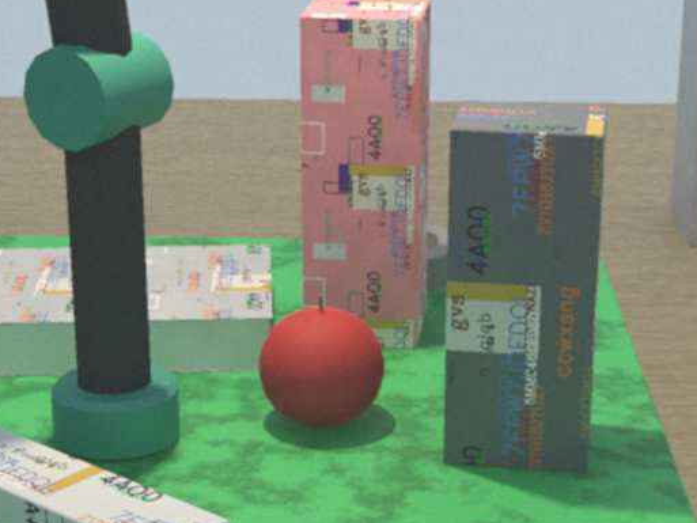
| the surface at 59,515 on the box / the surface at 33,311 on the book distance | 11.2 inches. |
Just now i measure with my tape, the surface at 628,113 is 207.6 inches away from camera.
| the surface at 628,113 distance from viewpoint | 207.6 inches. |
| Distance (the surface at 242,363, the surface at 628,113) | 172.9 inches. |
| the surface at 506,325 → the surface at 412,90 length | 7.9 inches. |
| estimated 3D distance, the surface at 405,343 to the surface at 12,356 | 9.5 inches. |
